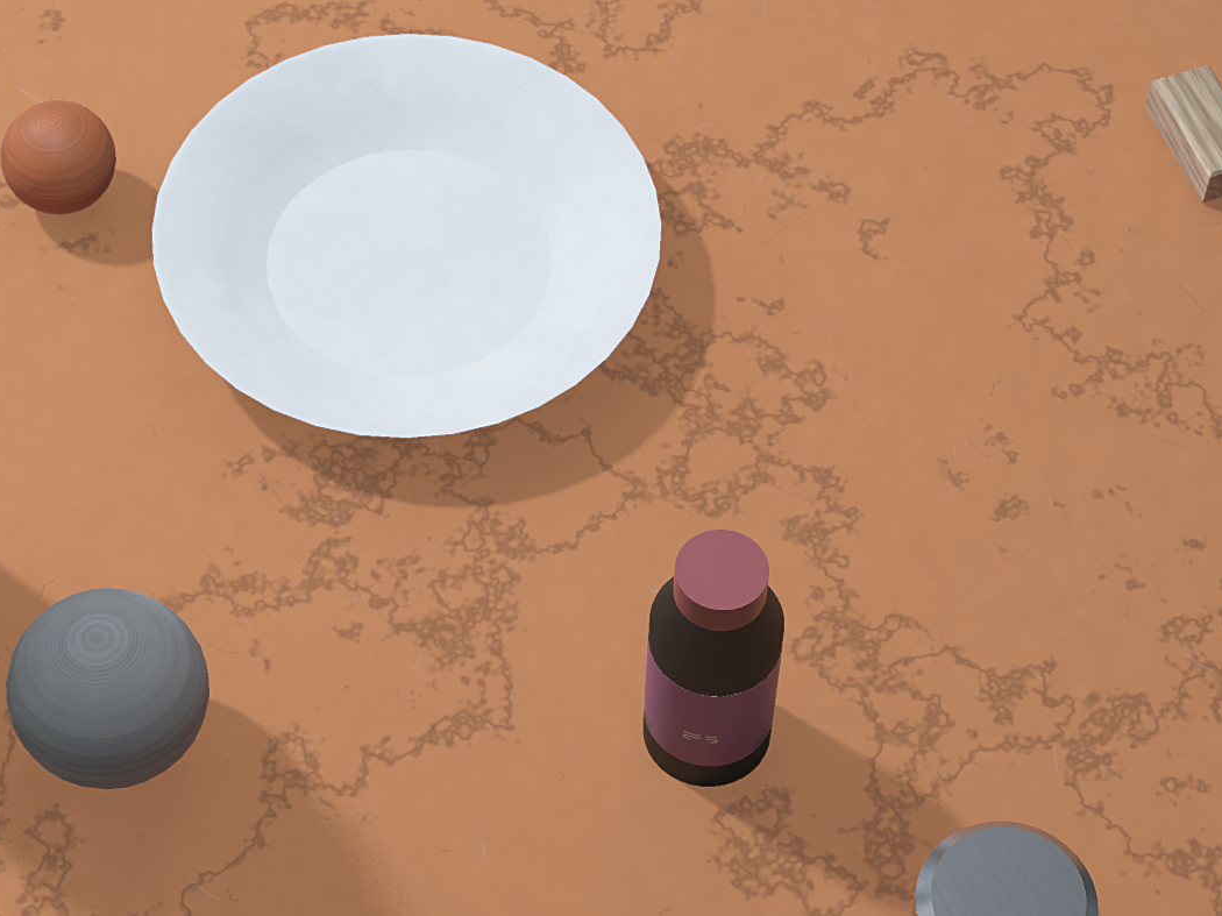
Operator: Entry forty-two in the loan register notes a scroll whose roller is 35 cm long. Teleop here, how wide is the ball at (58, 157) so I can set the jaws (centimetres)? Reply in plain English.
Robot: The true width of the ball at (58, 157) is 4.2 cm.
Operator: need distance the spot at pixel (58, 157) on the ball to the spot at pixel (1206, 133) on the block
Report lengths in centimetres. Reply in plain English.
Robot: The straight-line distance between the spot at pixel (58, 157) on the ball and the spot at pixel (1206, 133) on the block is 43.4 cm.
